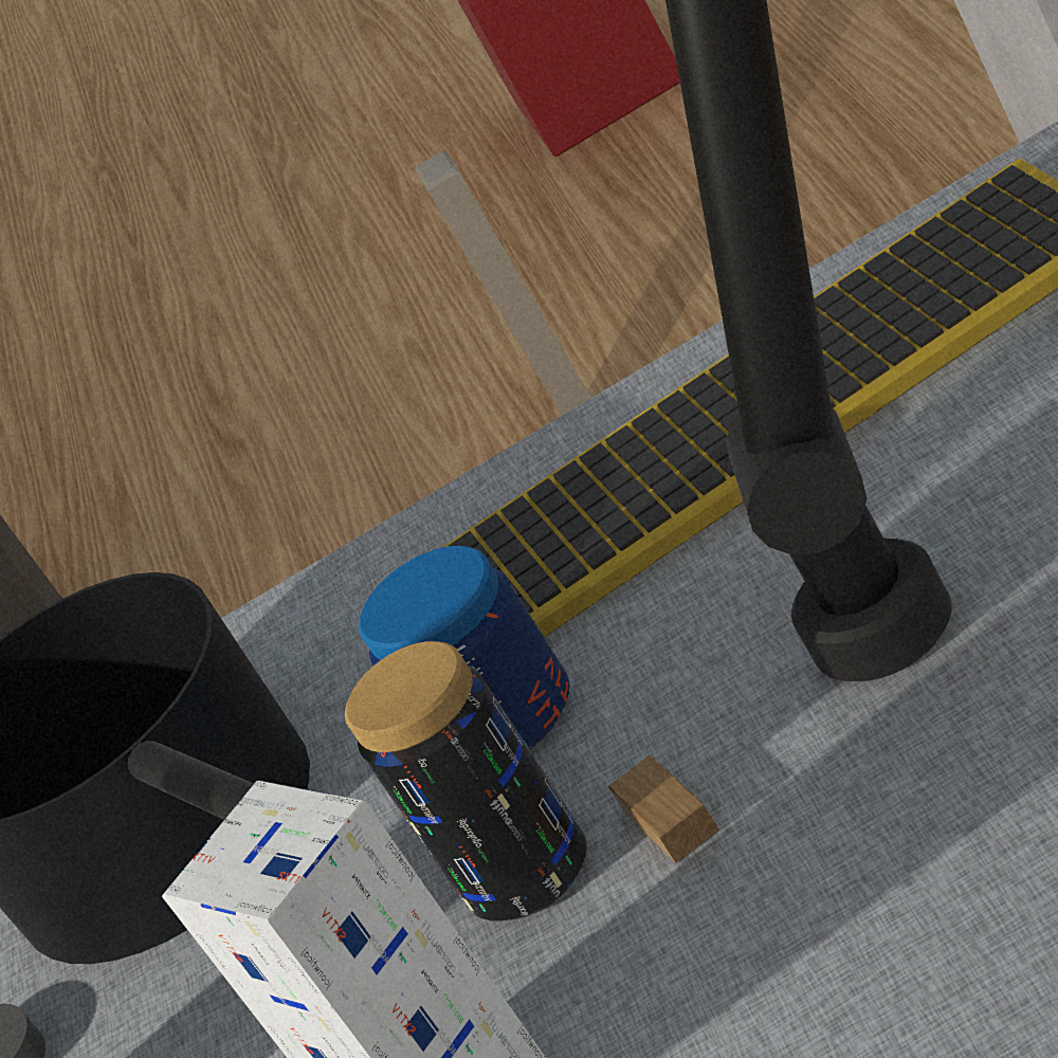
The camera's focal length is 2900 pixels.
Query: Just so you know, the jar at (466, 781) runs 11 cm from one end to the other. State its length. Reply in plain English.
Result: You said it's 11 cm.
